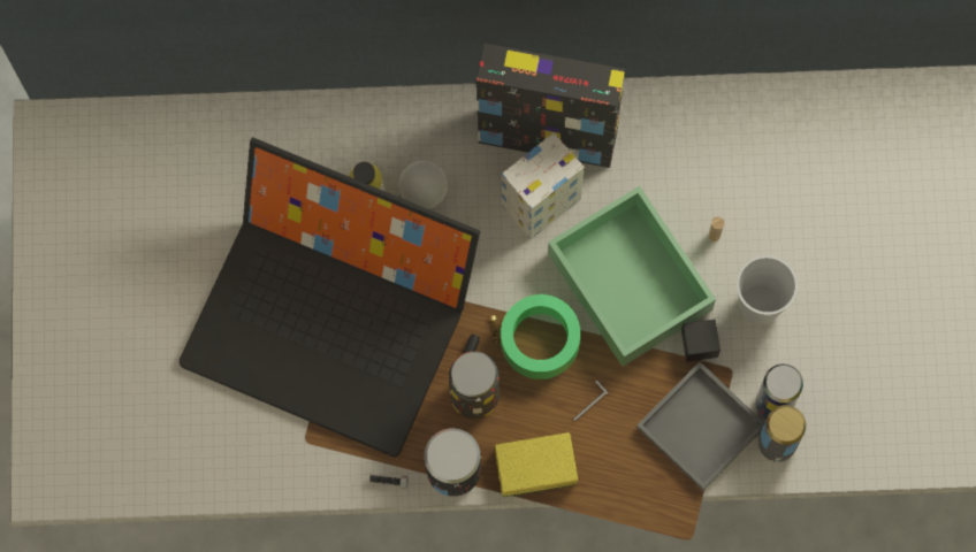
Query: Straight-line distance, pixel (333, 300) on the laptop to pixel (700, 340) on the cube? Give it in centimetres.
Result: 51 centimetres.
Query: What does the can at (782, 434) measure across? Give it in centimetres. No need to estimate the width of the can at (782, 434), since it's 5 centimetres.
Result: 5 centimetres.
